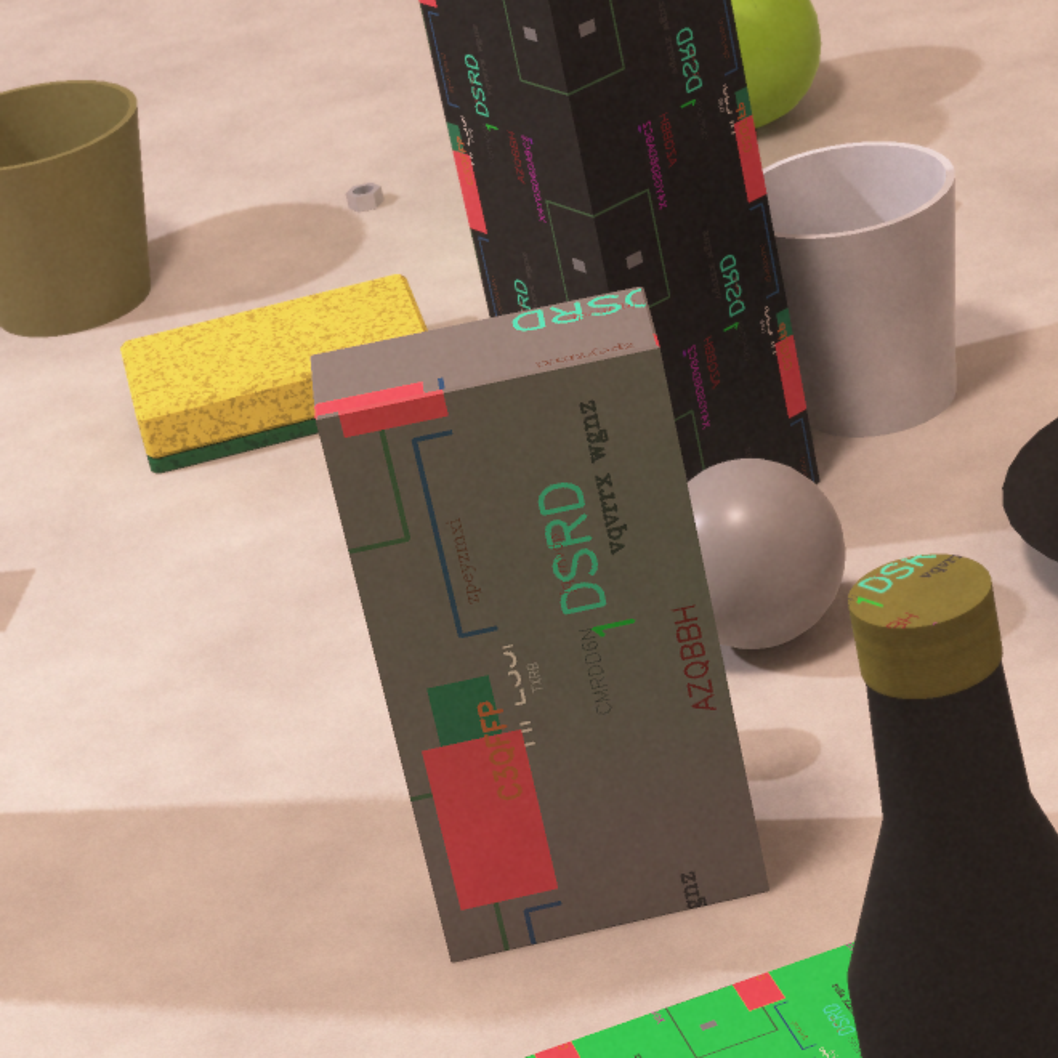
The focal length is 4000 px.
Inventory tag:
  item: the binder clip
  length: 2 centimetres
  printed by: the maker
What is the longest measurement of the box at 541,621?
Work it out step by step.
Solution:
Distance from the camera ~ 111.9 cm
Opposite edges: (474, 320), (602, 929)
Apparent size = sqrt((602 - 474)**2 + (929 - 320)**2) = 622 px
True size = distance from the camera * apparent size / focal length = 111.9 * 622 / 4000 = 17.4 cm
